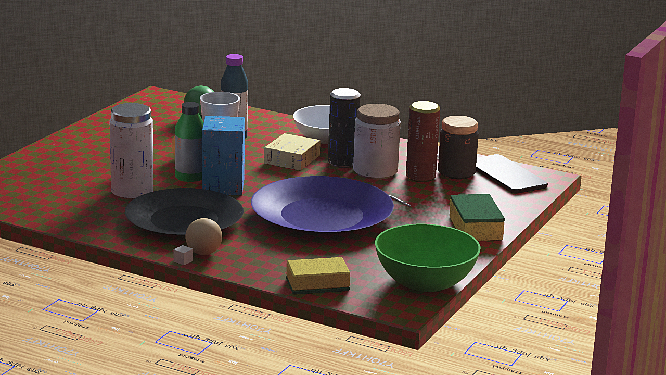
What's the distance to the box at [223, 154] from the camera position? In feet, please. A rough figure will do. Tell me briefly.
Roughly 9 feet from the viewpoint.
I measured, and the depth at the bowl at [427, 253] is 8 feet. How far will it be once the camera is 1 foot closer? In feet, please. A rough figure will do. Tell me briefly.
That comes to 7 feet.
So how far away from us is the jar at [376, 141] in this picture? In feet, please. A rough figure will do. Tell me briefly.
The depth is 9 feet.
